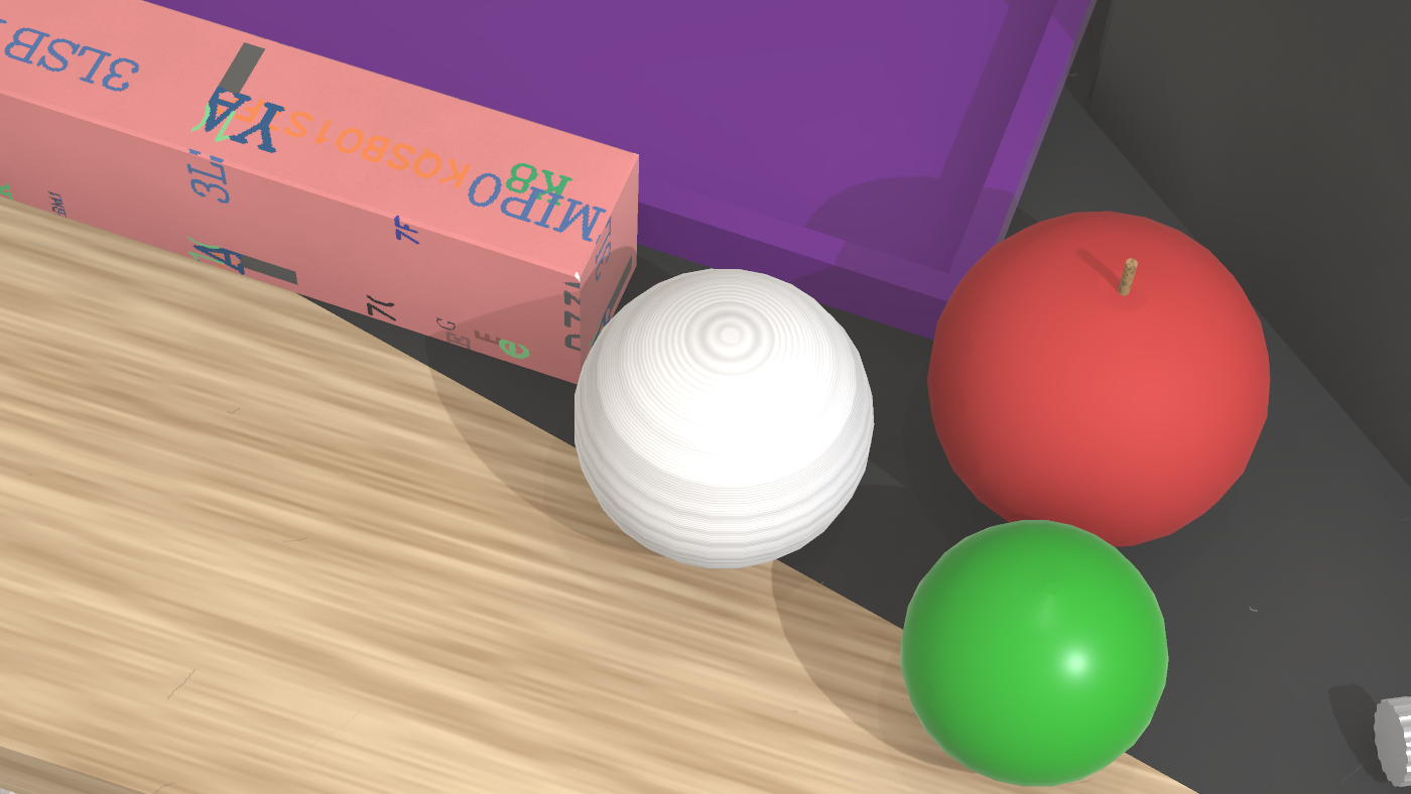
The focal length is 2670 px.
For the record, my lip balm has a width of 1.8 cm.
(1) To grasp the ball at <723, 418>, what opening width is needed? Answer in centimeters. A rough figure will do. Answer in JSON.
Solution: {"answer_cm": 6}
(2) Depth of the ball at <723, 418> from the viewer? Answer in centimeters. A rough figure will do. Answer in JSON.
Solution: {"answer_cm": 56}
